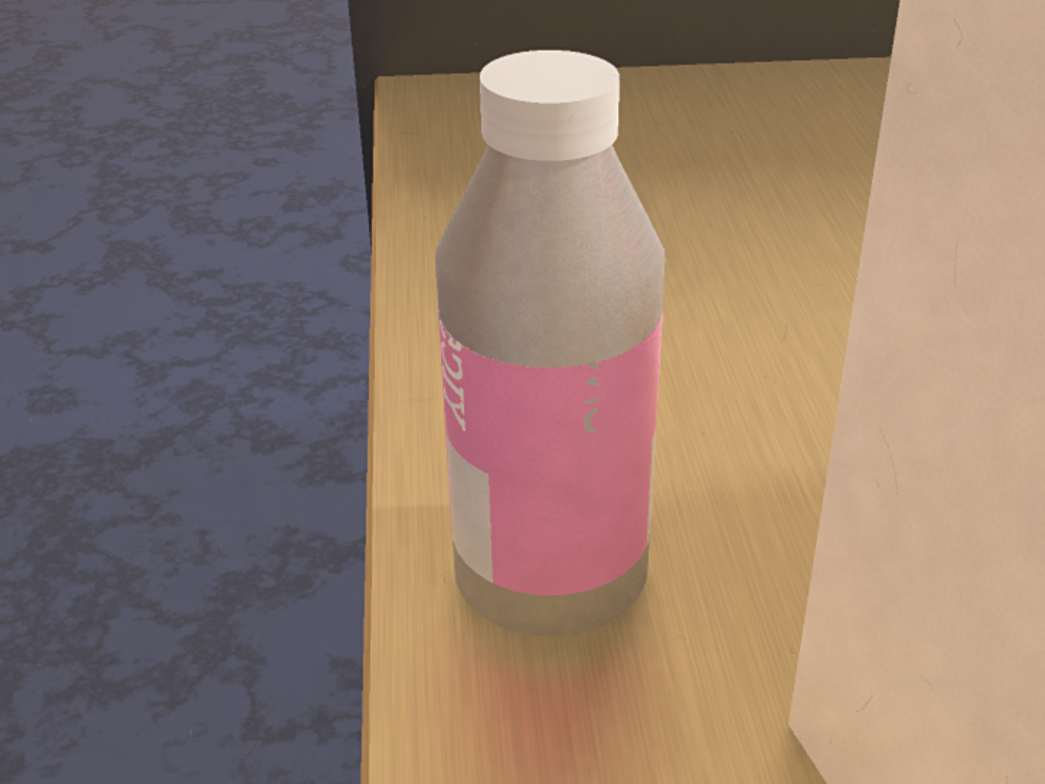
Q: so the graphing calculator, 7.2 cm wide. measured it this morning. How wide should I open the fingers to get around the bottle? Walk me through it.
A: Distance ~ 29.5 cm
Edge pixels: (440, 343), (659, 343)
Size in the image = 659 - 440 = 219 px
Focal length ~ 1260 px
Physical size = distance * size in the image / focal length = 29.5 * 219 / 1260 = 5.1 cm
